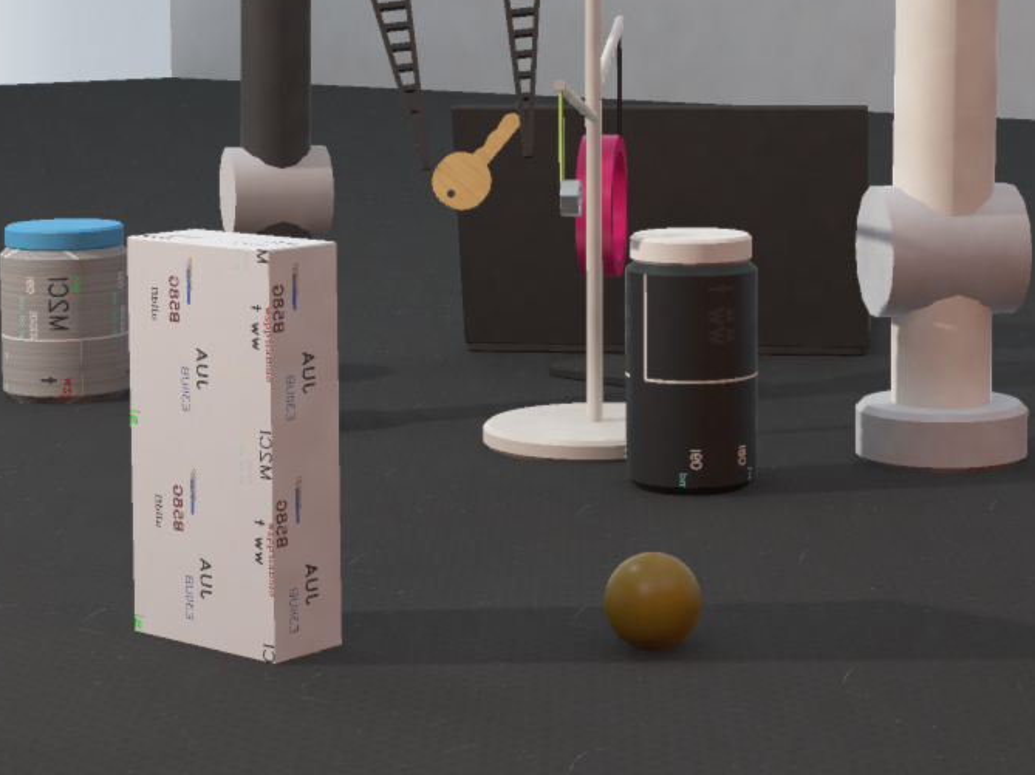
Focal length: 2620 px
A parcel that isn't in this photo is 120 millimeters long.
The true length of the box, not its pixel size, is 185 millimeters.
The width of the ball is 41 millimeters.
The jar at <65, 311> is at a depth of 1788 millimeters.
